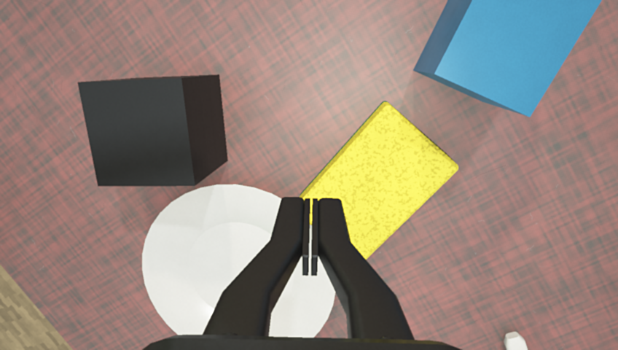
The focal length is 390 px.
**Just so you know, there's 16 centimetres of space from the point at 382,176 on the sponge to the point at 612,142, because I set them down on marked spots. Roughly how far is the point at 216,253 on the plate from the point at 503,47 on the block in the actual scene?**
About 25 centimetres.

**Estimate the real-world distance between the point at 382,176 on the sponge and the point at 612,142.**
16 centimetres.

